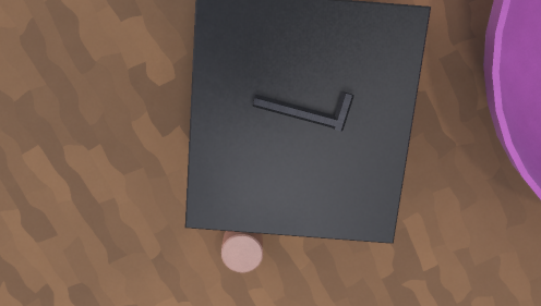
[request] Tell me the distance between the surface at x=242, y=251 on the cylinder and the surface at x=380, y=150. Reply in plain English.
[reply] Straight-line distance, the surface at x=242, y=251 on the cylinder to the surface at x=380, y=150: 0.116 m.
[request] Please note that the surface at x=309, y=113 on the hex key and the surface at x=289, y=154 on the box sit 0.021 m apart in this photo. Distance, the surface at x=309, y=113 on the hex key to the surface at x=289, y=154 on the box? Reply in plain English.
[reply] The segment joining the surface at x=309, y=113 on the hex key and the surface at x=289, y=154 on the box has a length of 0.021 m.
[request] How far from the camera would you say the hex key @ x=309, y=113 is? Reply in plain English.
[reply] The hex key @ x=309, y=113 has a depth from the camera of 0.229 m.
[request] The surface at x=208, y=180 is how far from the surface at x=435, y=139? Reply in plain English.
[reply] In the real scene, the surface at x=435, y=139 and the surface at x=208, y=180 are separated by 0.15 m, point to point.
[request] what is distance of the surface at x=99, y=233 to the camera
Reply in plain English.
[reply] The camera sees the surface at x=99, y=233 at a depth of 0.329 m.
